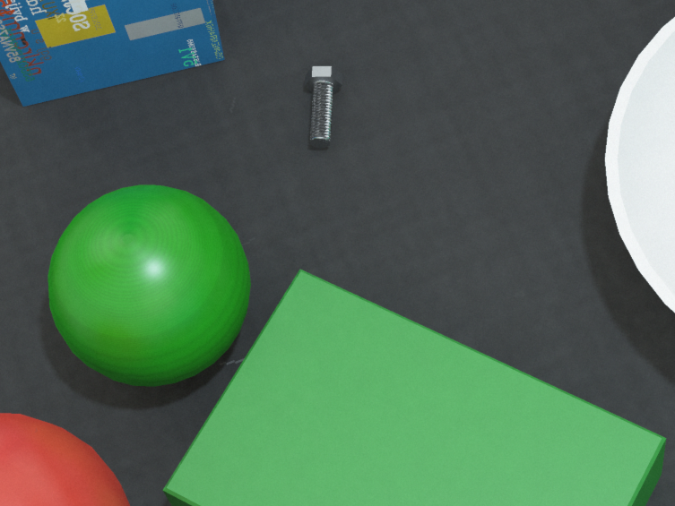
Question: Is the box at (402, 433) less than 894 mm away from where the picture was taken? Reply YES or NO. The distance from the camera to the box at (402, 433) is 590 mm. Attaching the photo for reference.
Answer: YES

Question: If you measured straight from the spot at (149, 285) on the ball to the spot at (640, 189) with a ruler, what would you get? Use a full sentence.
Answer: In the real scene, the spot at (149, 285) on the ball and the spot at (640, 189) are separated by 174 mm, point to point.

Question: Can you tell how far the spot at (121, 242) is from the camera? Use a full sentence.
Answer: In camera coordinates, the spot at (121, 242) has a depth of 595 mm.

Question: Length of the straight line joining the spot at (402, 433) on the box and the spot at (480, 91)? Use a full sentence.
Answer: The vector from the spot at (402, 433) on the box to the spot at (480, 91) has a length of 160 mm.

